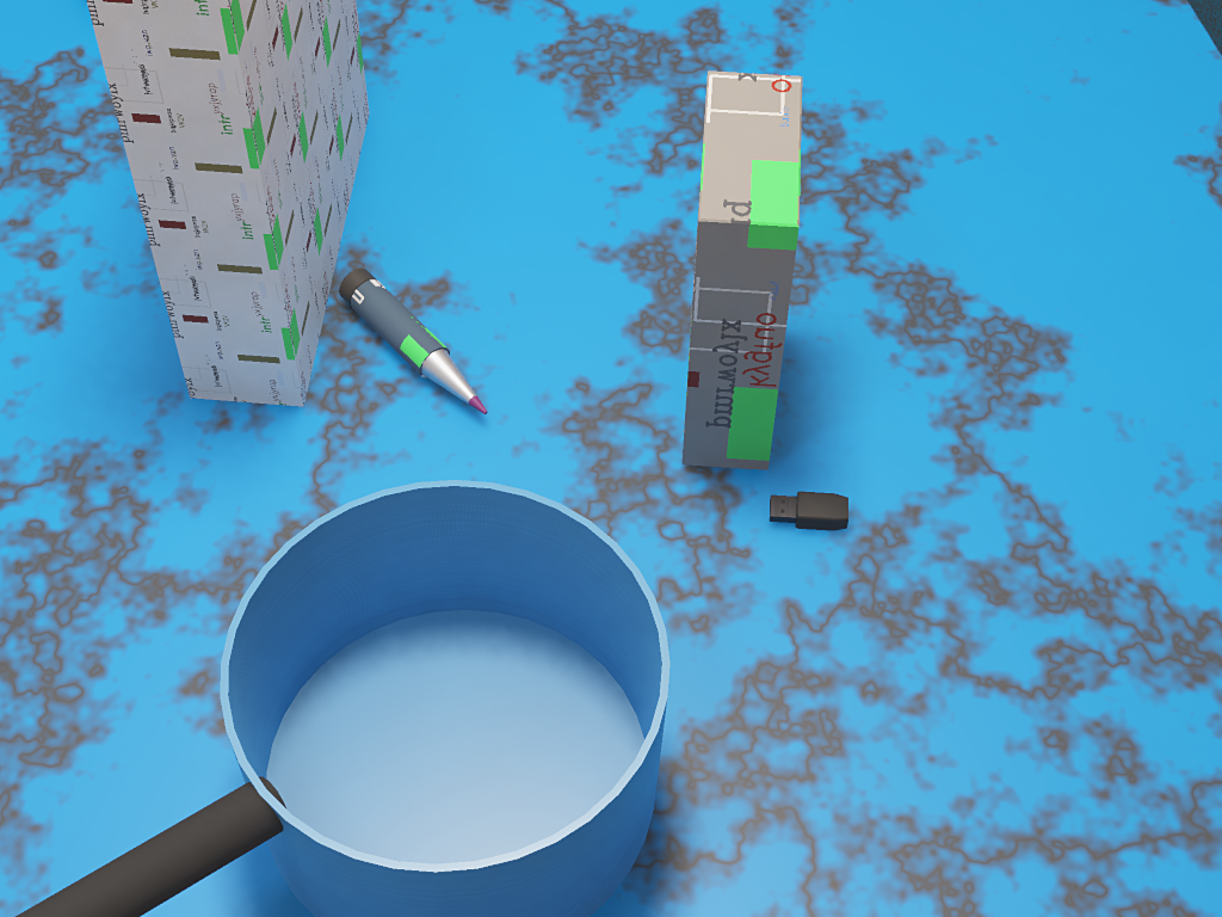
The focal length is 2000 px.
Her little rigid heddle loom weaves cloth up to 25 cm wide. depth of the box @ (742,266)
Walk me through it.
Actual span ≈ 4.0 cm
Edge pixels: (695, 267), (793, 273)
Span in the image = √((793 - 695)² + (273 - 267)²) = 98 px
Depth = focal length × actual span / span in the image = 2000 × 4.0 / 98 = 81.6 cm
